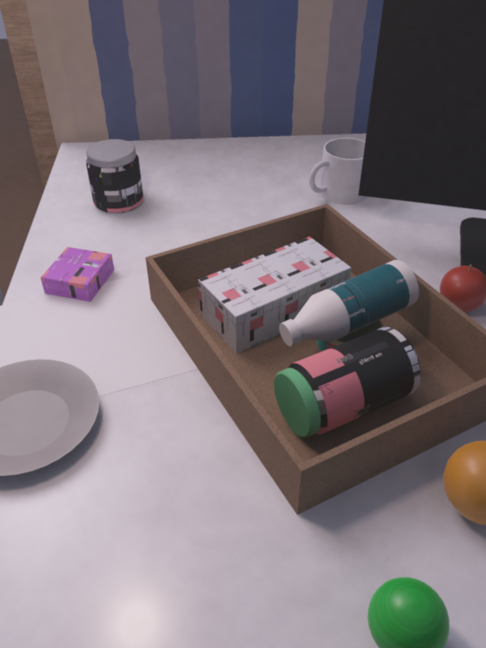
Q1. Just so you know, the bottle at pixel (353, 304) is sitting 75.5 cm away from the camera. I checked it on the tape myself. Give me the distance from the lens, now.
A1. 75.5 cm.

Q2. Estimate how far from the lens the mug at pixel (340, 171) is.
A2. ~108.3 cm.

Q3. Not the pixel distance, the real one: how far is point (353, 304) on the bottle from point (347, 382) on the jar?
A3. ~11.9 cm.

